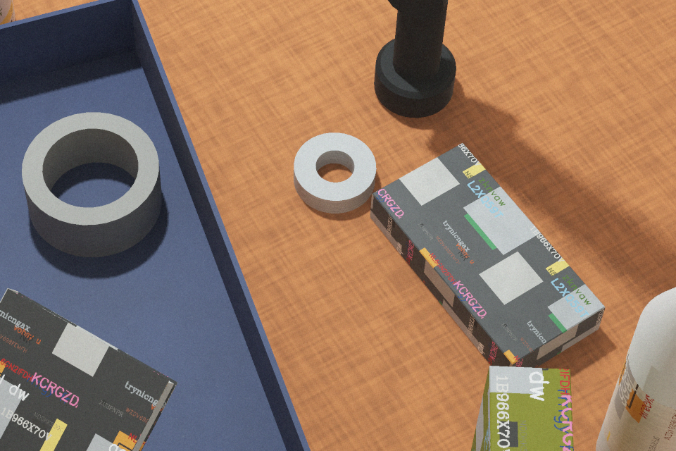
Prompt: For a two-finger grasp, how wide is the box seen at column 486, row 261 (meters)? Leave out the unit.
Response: 0.1

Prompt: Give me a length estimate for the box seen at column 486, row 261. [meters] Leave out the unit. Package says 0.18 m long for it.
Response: 0.18

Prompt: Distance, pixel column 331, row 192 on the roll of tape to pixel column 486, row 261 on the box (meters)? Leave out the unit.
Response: 0.14

